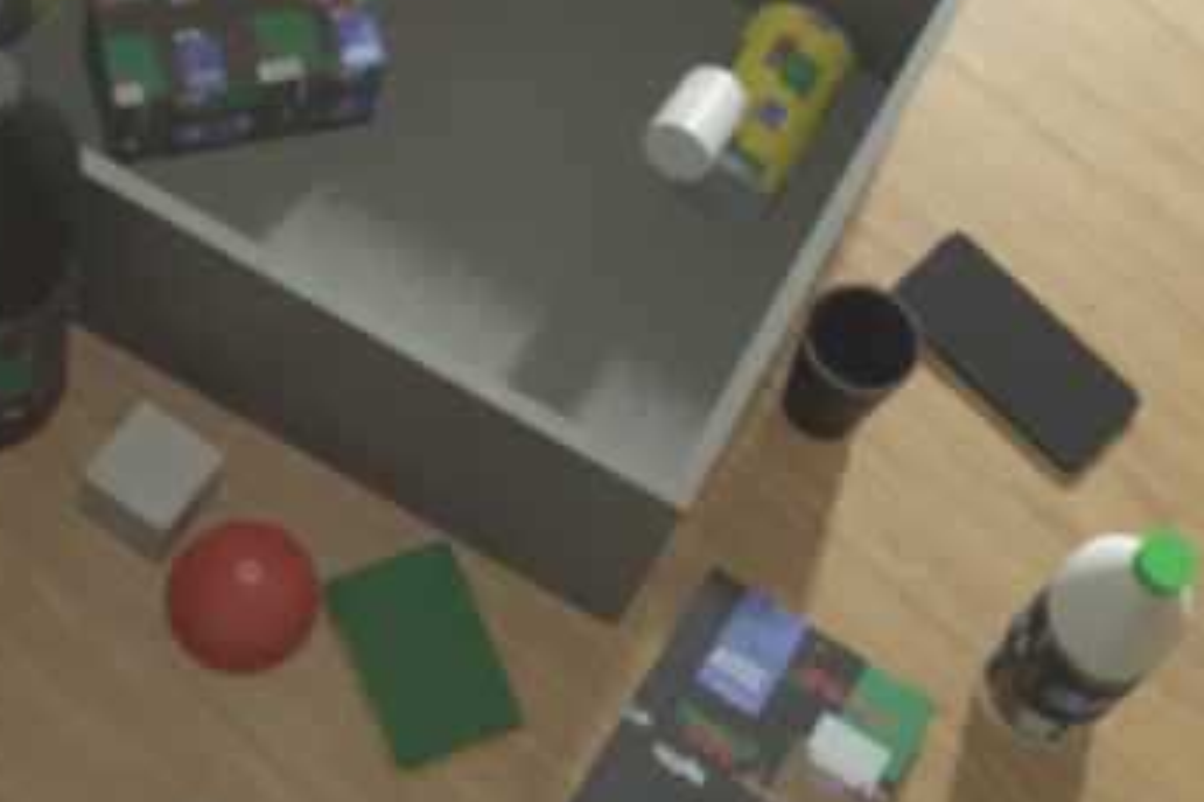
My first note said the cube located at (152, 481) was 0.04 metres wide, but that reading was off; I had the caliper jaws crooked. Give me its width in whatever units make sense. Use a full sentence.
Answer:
Measured across, the cube located at (152, 481) comes to 0.06 metres.
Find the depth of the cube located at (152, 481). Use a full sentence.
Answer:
The cube located at (152, 481) has a depth from the camera of 1.41 metres.
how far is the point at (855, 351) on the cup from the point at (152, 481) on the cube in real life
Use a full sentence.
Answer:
The point at (152, 481) on the cube and the point at (855, 351) on the cup are 0.4 metres apart.
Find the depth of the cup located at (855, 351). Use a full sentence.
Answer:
The depth of the cup located at (855, 351) is 1.56 metres.
